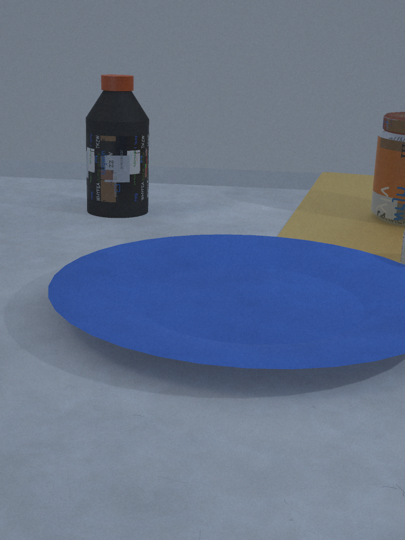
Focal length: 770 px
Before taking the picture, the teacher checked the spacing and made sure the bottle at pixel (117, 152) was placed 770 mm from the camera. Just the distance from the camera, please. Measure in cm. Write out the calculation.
Distance from the camera = 77.0 cm (from the question)
No estimate is needed, so the answer is 77.0 cm.
